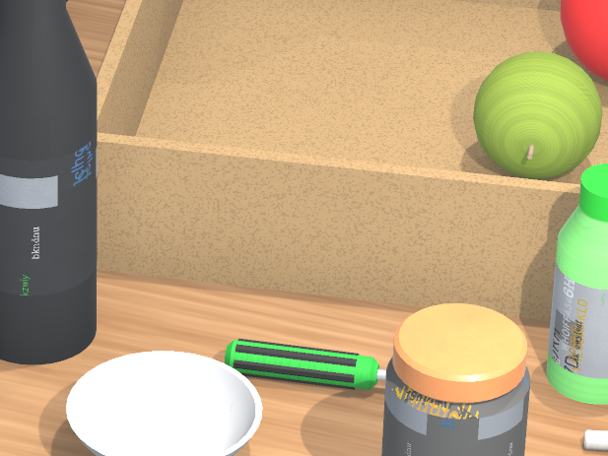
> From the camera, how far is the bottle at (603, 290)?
Maybe 172cm.
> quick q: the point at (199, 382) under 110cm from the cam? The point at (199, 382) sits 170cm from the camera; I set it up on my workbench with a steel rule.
no
